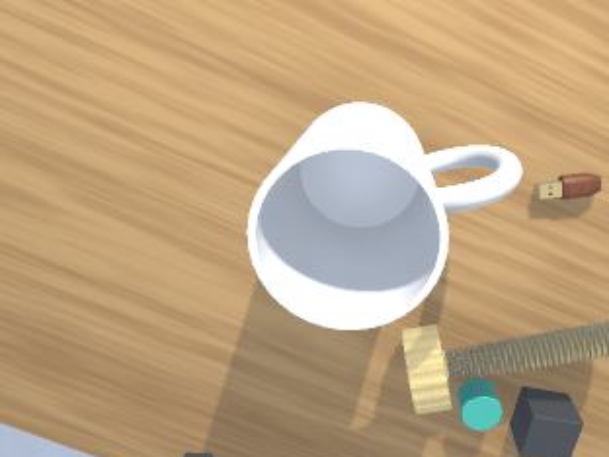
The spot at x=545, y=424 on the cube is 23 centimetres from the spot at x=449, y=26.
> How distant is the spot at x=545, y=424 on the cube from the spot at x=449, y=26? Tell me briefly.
I'll go with the given 23 centimetres.
